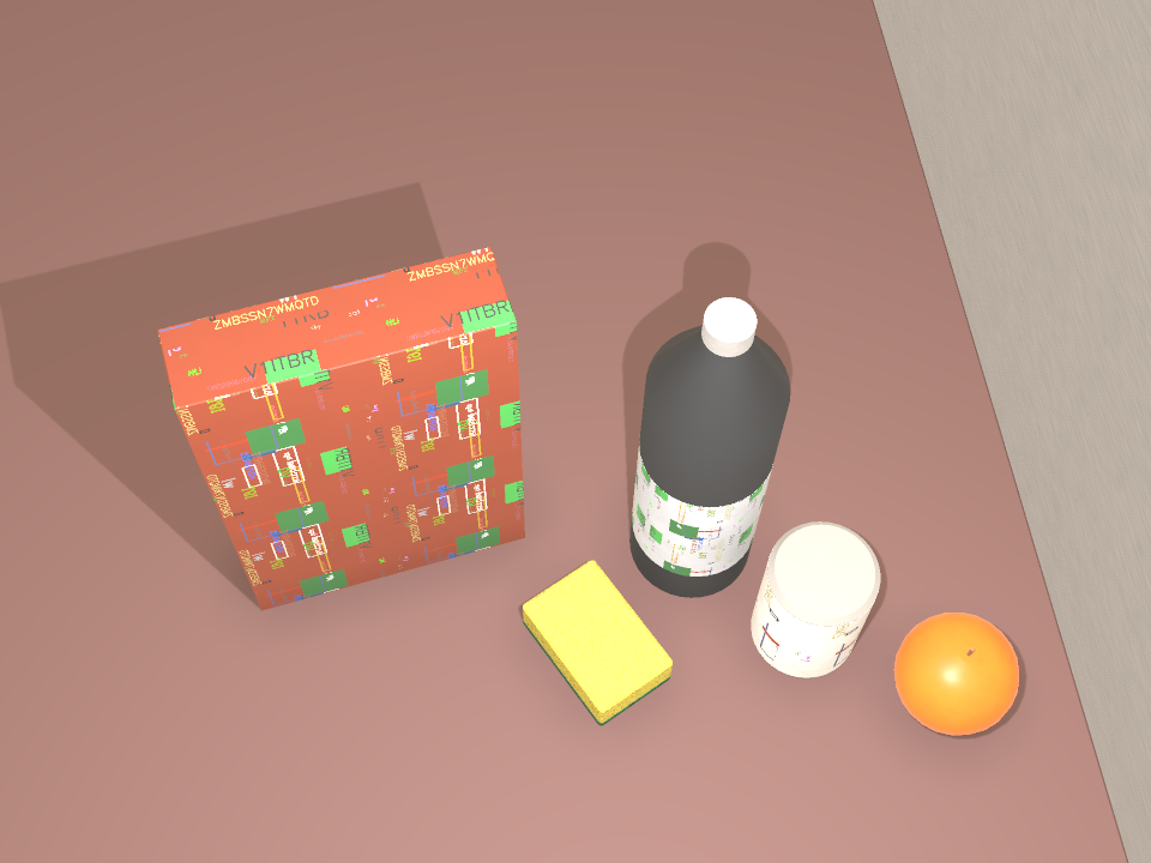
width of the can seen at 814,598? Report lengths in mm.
71 mm
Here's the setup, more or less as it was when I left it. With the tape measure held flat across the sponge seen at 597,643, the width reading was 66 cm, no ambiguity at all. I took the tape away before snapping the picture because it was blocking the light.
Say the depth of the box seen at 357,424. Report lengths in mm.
976 mm
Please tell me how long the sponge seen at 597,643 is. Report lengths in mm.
99 mm
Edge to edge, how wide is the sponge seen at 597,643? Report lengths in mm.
66 cm can't be right. It looks like about 66 mm.
